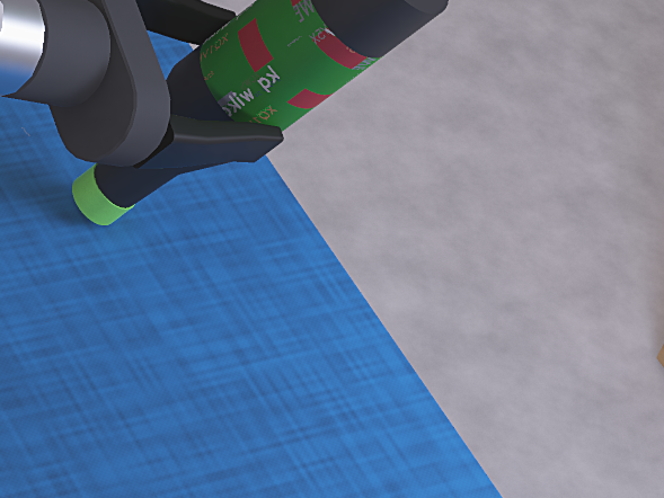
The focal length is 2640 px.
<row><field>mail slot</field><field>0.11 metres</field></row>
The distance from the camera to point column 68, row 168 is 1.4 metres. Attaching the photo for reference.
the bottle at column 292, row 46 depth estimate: 1.26 metres.
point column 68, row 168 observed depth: 1.4 metres.
